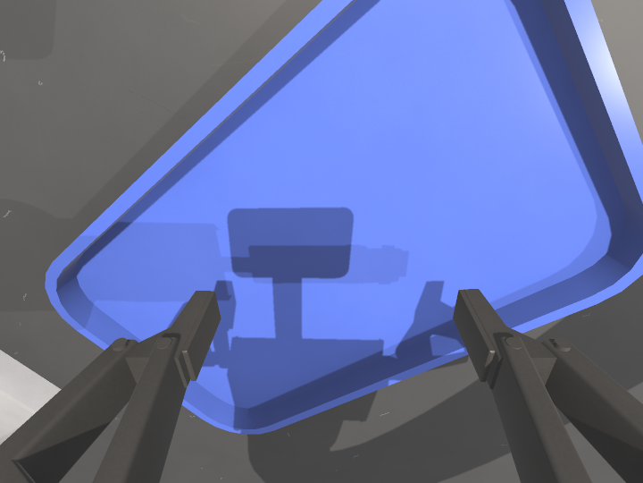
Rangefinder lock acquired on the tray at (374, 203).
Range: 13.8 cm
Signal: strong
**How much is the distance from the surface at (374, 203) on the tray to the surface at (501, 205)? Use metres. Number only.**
0.048

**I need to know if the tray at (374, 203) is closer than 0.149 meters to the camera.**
yes

